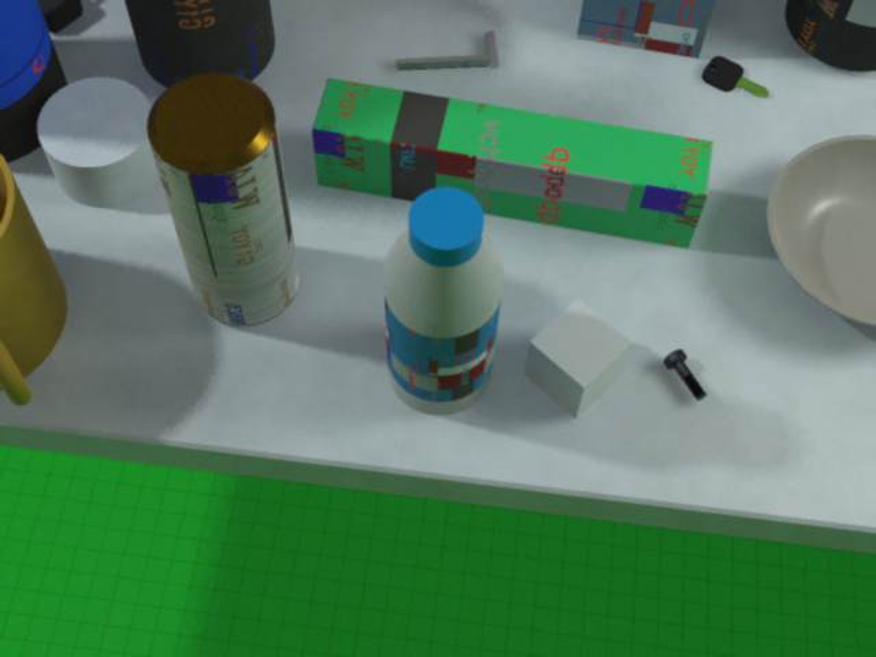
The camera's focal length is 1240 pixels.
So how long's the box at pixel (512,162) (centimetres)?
19.6 cm
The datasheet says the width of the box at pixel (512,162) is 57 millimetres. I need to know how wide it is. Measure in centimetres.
5.7 cm
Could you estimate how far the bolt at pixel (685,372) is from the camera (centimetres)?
61.1 cm
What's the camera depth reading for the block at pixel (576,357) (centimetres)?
58.4 cm
